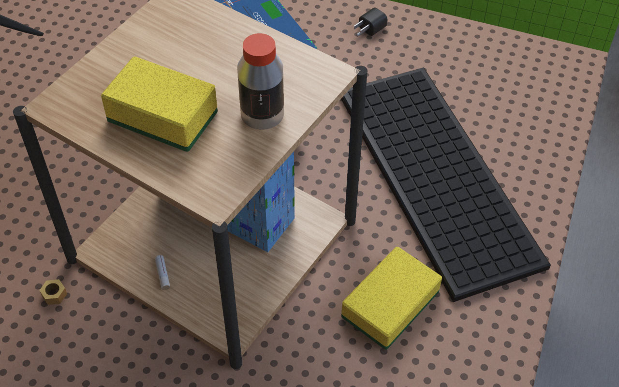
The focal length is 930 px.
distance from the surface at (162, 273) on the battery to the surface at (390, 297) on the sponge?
That's roughly 27.1 centimetres.
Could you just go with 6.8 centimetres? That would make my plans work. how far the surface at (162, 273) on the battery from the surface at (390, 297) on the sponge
27.1 centimetres or so.
